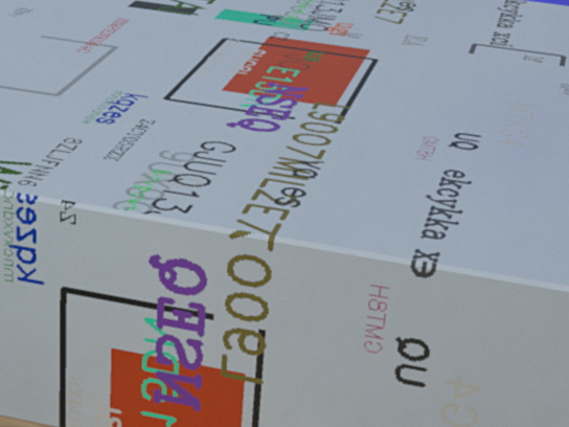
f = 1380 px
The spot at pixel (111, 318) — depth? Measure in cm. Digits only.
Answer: 27.2
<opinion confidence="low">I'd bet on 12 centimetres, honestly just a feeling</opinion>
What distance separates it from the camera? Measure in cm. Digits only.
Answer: 27.2
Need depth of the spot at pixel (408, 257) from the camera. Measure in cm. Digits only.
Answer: 25.3
